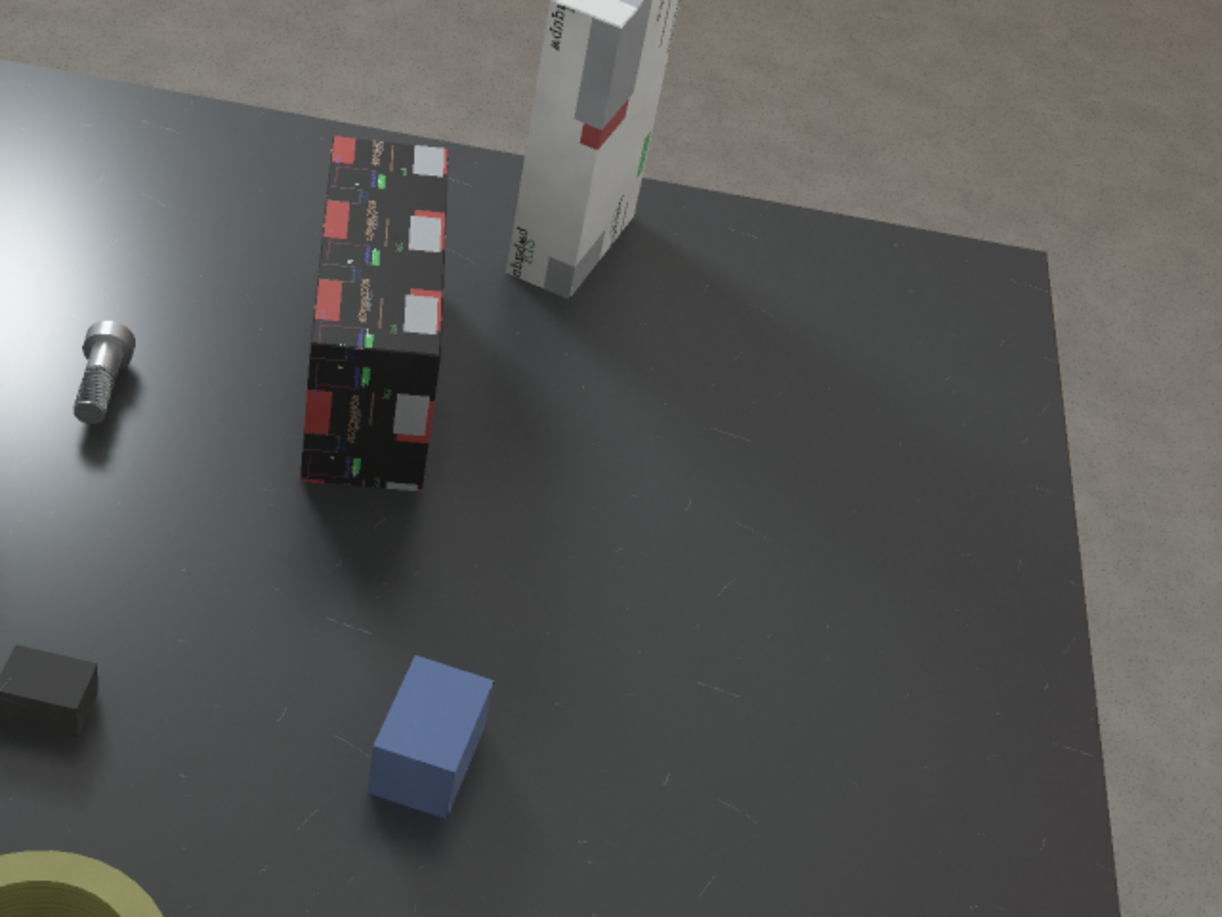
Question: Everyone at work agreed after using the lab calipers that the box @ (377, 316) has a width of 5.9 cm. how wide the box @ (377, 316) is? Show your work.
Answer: Actual size ≈ 5.9 cm (your figure)
No estimate is needed, so the answer is 5.9 cm.
